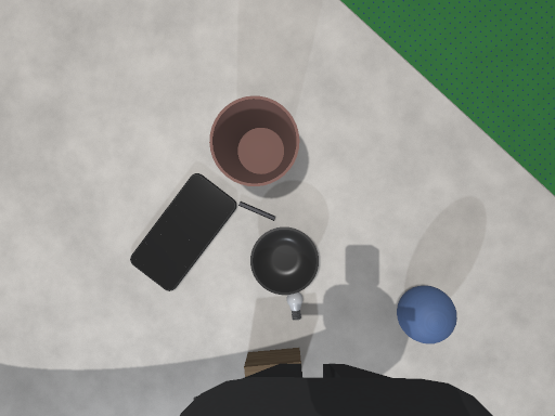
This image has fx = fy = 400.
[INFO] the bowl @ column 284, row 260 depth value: 20in
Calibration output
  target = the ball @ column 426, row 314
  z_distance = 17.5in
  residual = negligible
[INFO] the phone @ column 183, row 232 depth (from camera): 19.9in
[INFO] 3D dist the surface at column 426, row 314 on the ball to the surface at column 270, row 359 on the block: 7.5in
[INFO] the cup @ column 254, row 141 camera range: 19.8in
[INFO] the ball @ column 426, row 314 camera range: 17.5in
